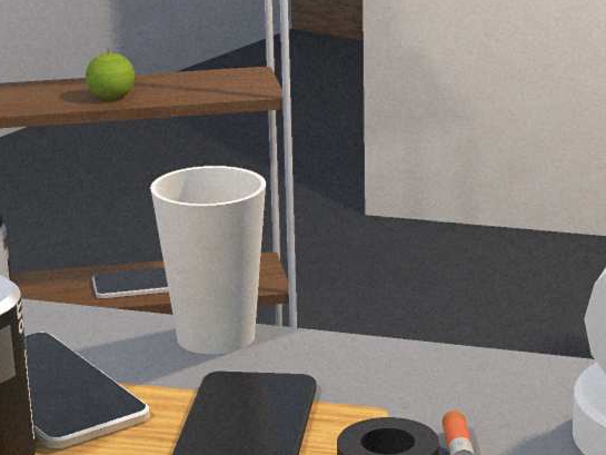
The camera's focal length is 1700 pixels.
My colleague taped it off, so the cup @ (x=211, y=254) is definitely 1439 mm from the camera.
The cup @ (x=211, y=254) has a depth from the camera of 1439 mm.
